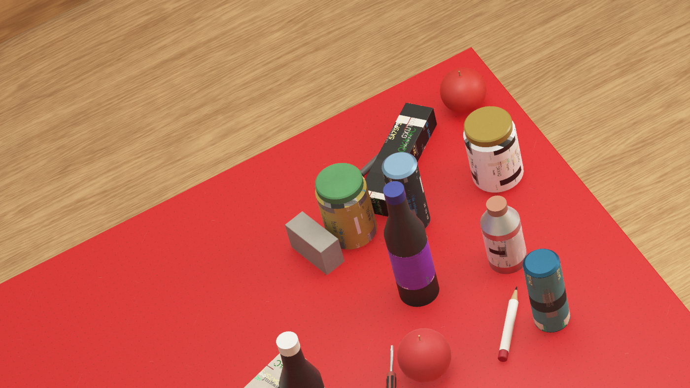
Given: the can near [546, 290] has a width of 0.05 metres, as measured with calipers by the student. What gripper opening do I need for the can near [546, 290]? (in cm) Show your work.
Real span ≈ 5.0 cm (given)
Answer: 5.0 cm
